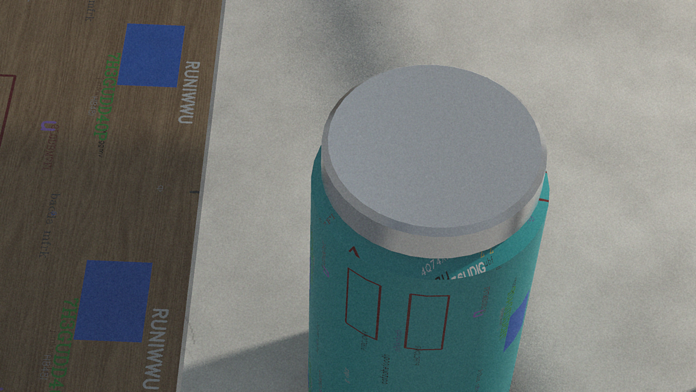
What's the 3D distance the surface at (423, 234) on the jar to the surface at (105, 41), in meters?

around 1.251 metres

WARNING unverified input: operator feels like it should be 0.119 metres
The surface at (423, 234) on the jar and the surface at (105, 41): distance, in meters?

around 1.251 metres

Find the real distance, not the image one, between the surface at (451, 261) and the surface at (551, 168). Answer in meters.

around 0.208 metres

